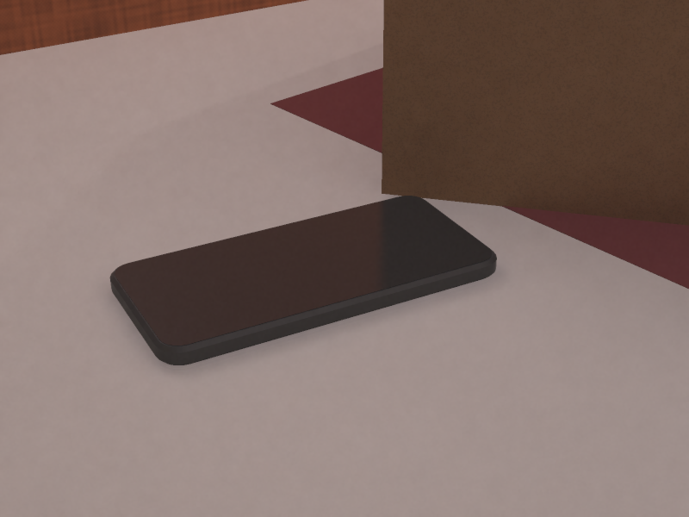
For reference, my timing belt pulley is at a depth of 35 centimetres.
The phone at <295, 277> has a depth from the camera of 44 centimetres.
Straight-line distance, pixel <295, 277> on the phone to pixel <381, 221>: 6 centimetres.
